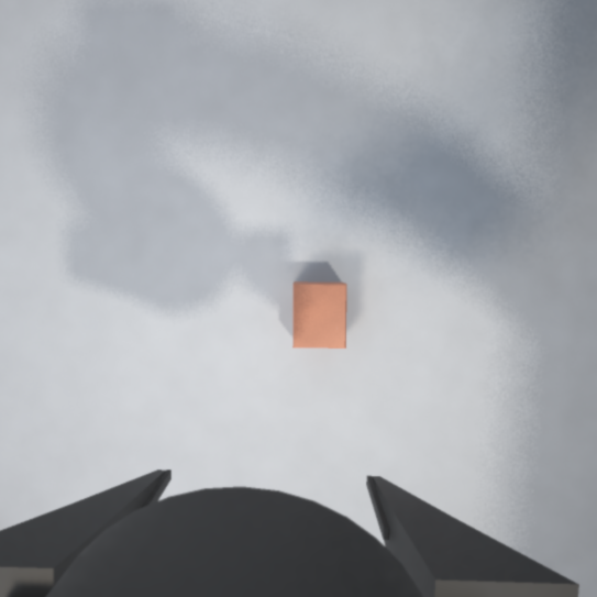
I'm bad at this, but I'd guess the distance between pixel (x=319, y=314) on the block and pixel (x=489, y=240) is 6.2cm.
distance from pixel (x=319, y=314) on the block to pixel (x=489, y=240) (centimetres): 13.7
